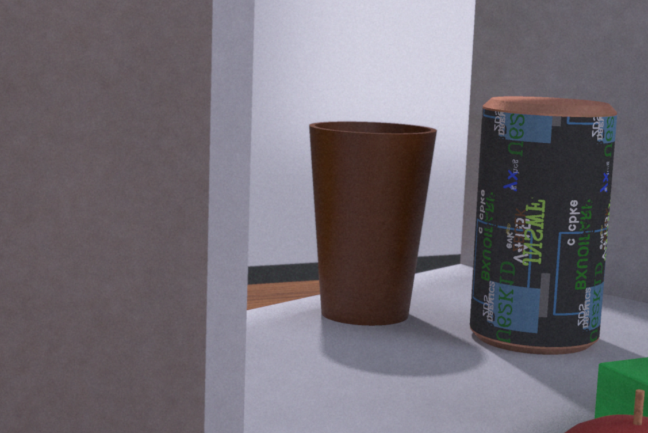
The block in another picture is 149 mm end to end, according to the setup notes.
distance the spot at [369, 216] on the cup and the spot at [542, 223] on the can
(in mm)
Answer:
That's roughly 91 mm.
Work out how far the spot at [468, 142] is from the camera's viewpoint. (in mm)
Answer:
The spot at [468, 142] sits about 752 mm away.
